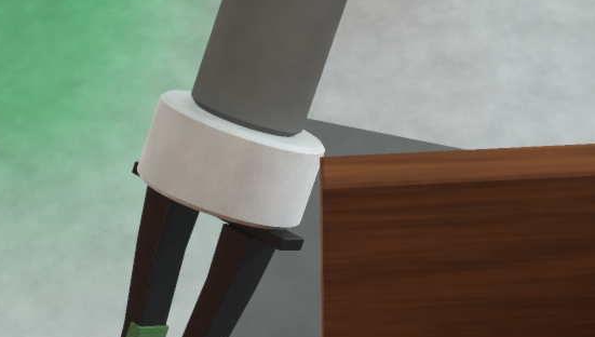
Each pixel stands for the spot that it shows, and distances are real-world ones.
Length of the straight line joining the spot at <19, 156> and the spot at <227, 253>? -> Approx. 1.767m.
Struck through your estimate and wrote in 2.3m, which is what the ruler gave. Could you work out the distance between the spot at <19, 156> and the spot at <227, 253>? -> 2.3m.
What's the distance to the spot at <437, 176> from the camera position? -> Approx. 0.657m.
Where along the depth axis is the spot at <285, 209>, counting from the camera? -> Approx. 0.926m.
